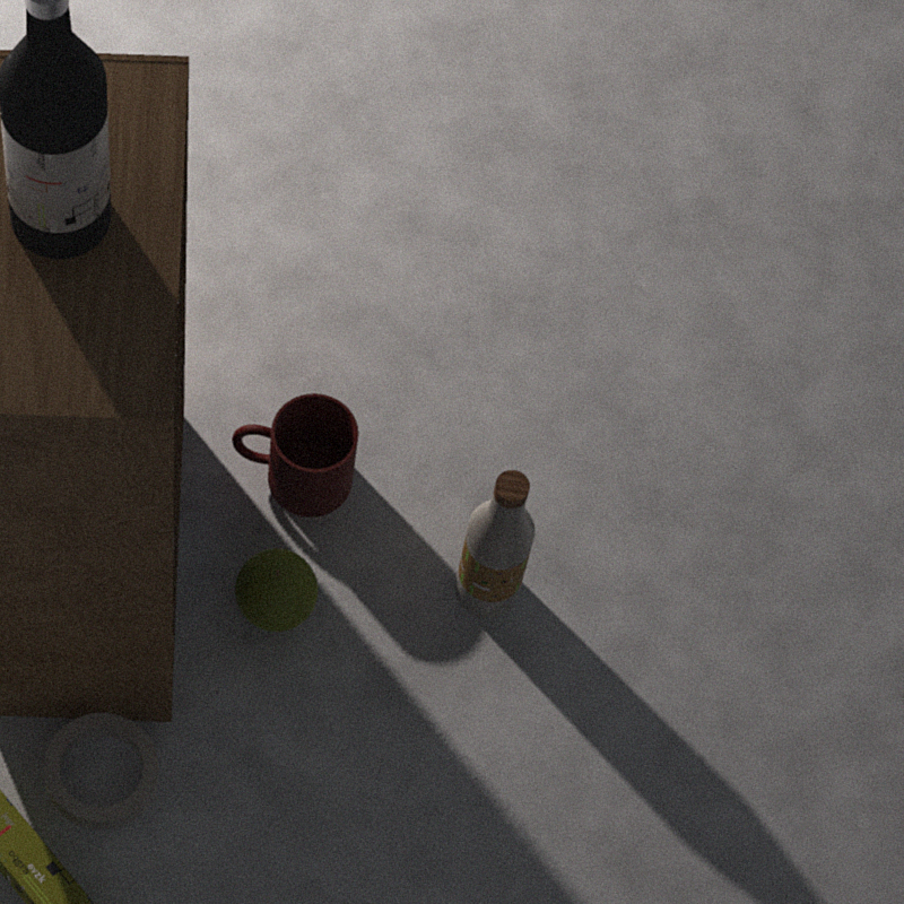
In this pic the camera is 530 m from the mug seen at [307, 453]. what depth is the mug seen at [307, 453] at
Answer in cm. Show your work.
530 m can't be right, so I'll go by the picture.
True span ~ 9.5 cm
Endpoints: (268, 479), (357, 430)
Span in the image = sqrt((357 - 268)**2 + (479 - 430)**2) = 102 px
Focal length ~ 2980 px
Distance from the camera = focal length * true span / span in the image = 2980 * 9.5 / 102 = 277.5 cm
